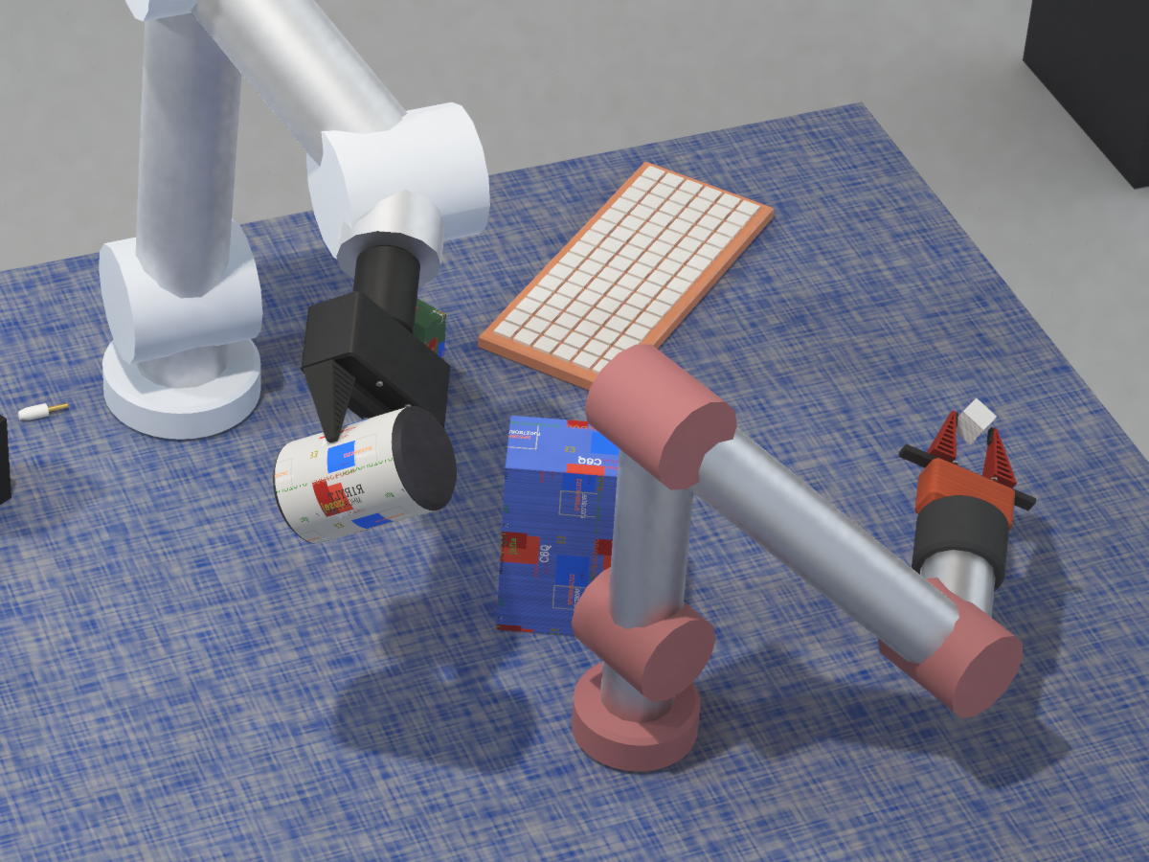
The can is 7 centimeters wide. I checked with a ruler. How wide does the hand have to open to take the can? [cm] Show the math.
True size ≈ 7.0 cm (your figure)
So the width is 7.0 cm.
